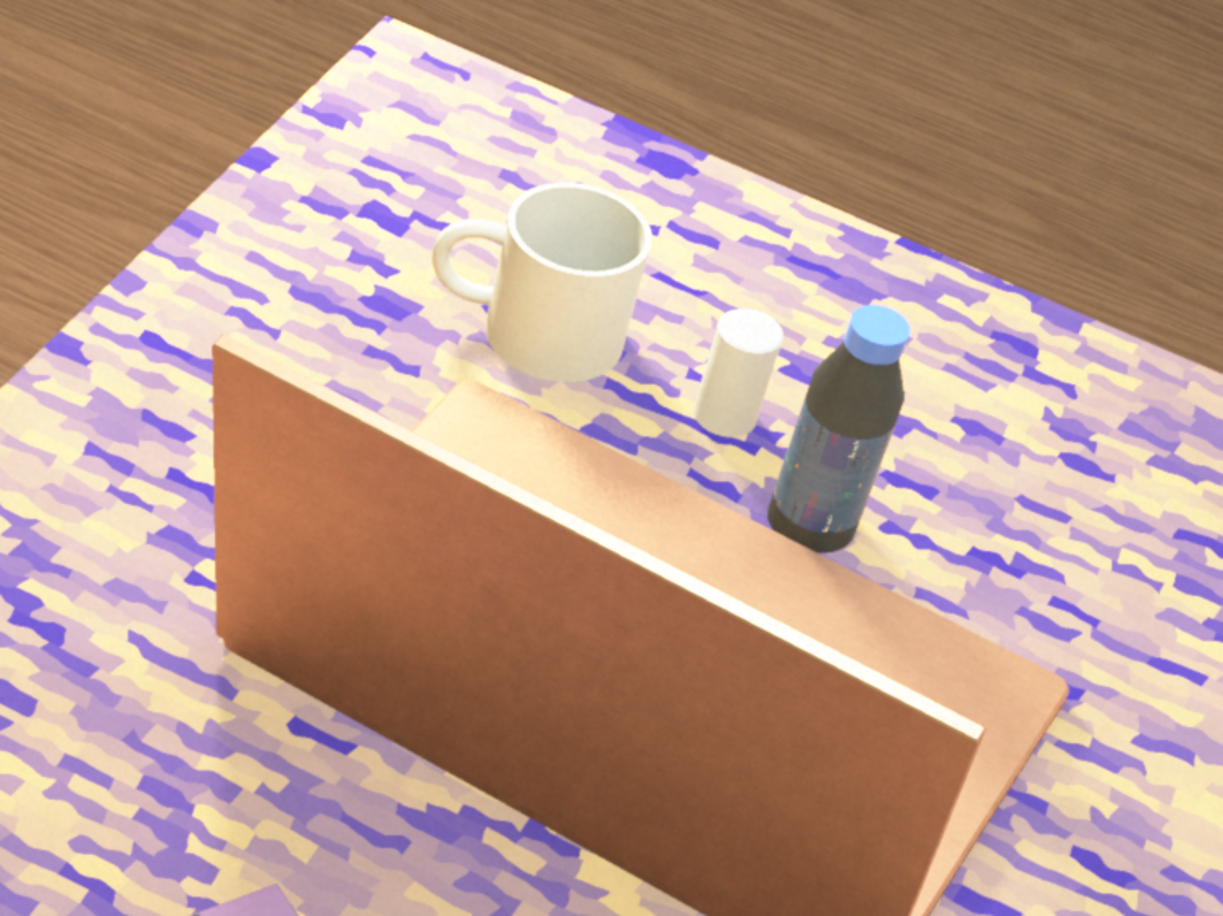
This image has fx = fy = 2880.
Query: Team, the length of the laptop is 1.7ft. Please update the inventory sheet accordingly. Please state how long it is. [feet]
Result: 1.7ft
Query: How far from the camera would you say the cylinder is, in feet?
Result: 6.4ft
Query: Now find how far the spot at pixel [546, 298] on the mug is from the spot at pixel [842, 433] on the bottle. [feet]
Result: 0.8ft
